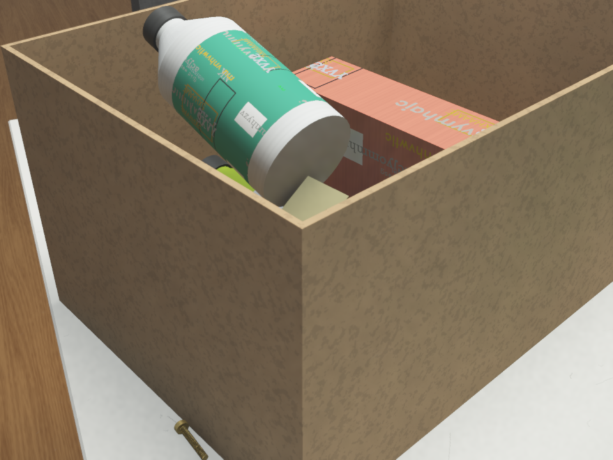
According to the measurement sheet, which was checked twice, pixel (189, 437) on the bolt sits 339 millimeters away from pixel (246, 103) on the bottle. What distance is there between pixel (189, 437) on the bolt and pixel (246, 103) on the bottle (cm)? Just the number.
33.9
